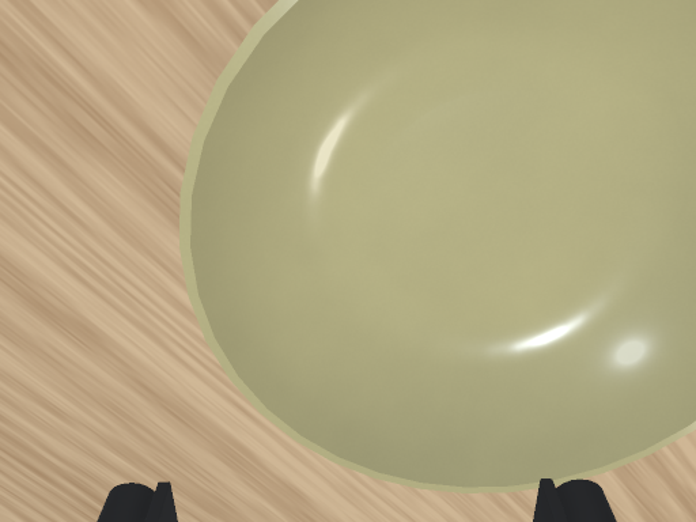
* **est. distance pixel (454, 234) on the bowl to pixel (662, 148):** 6.7 centimetres
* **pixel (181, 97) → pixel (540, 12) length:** 10.5 centimetres
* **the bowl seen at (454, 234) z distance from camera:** 20.9 centimetres
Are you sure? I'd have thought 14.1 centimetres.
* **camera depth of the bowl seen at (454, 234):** 20.9 centimetres
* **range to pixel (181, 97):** 19.2 centimetres
